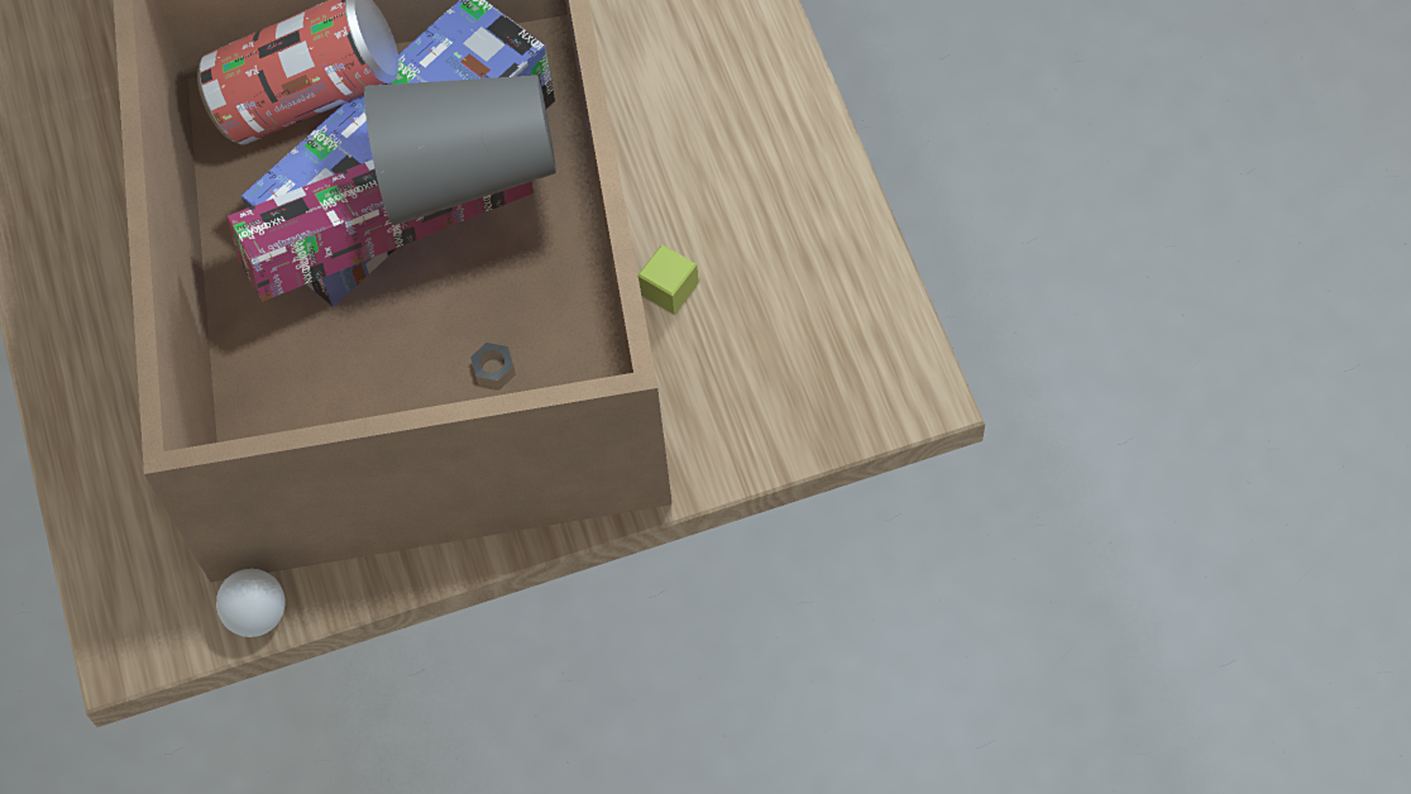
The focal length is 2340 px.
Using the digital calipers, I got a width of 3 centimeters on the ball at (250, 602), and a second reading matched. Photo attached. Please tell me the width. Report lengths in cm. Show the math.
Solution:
Actual span: about 3.0 cm (your figure)
So the width is 3.0 cm.
